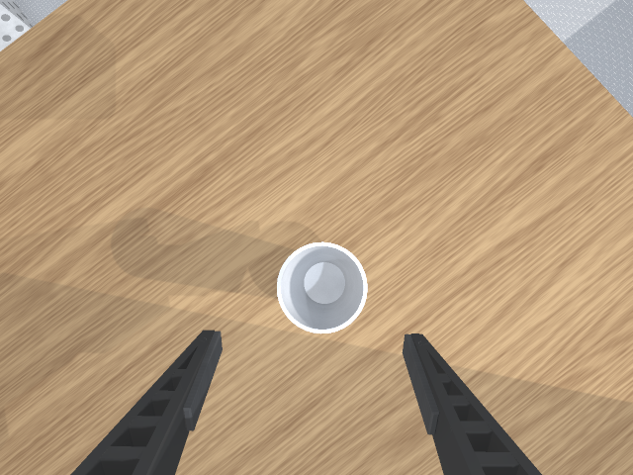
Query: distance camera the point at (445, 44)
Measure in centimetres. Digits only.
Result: 39.9
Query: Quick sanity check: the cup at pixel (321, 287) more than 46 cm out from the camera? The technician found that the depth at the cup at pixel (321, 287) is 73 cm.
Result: yes
